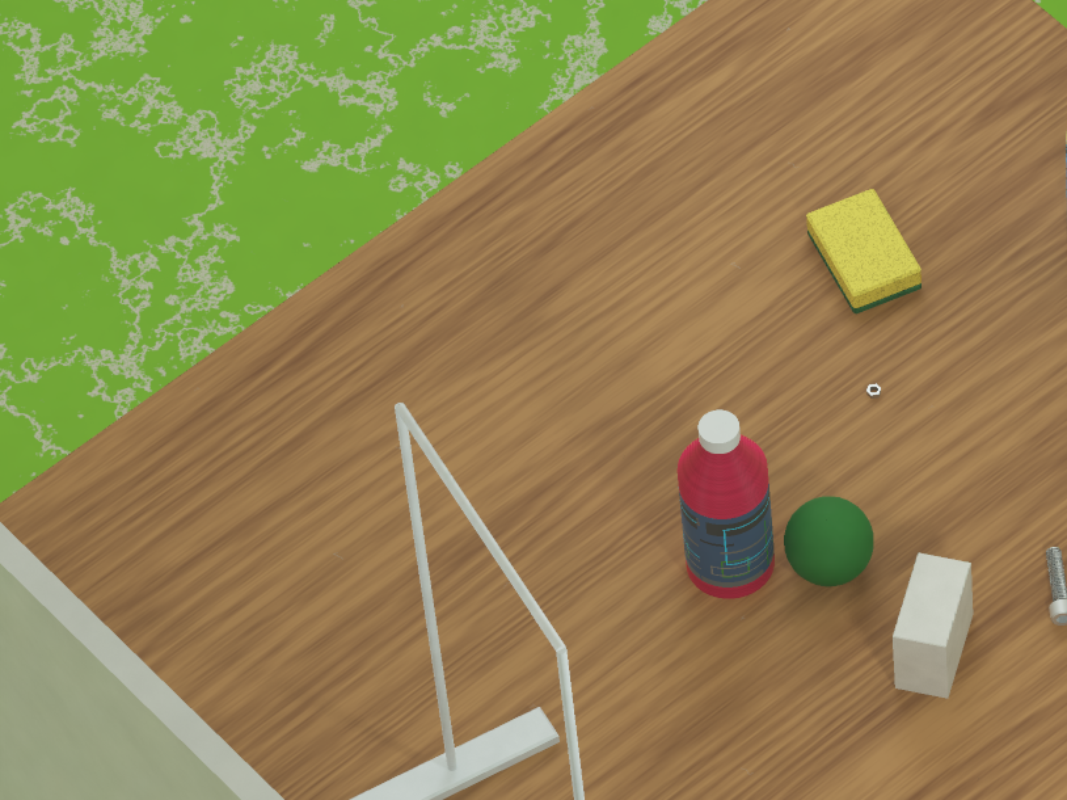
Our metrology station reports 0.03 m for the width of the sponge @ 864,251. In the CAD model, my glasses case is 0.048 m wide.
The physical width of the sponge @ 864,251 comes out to 0.03 m.
